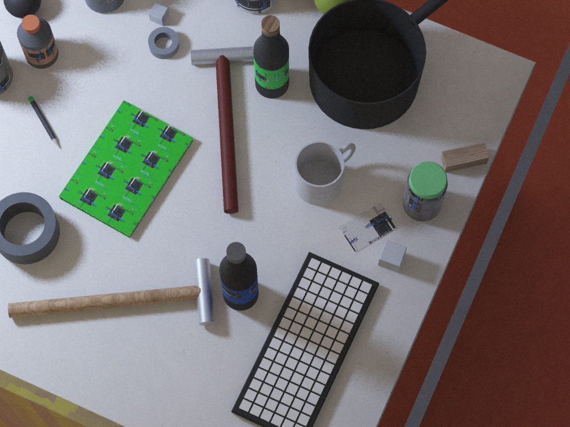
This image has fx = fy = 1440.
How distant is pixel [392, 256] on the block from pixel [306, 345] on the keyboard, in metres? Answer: Approx. 0.21 m
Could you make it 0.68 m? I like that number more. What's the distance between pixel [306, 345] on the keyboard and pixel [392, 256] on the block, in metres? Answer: Approx. 0.21 m
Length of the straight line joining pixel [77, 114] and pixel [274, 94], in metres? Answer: Approx. 0.35 m
